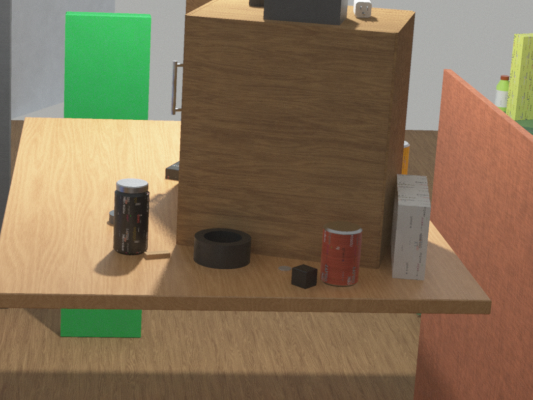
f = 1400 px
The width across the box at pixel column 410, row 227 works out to 0.07 m.
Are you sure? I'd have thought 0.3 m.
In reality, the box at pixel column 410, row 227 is 0.07 m wide.
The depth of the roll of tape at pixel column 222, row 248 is 2.71 m.
